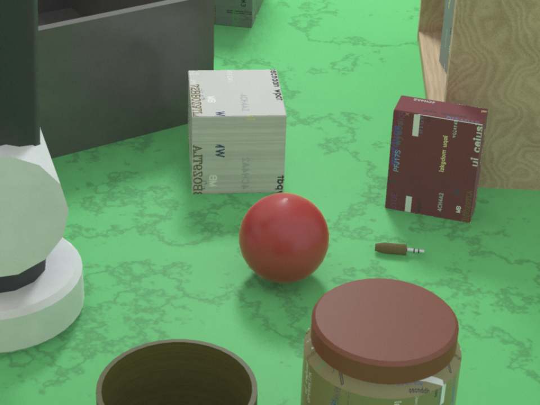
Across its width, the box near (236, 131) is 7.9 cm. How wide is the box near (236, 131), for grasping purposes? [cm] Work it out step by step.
Physical size ≈ 7.9 cm (given)
There's nothing to calculate: the width is 7.9 cm.
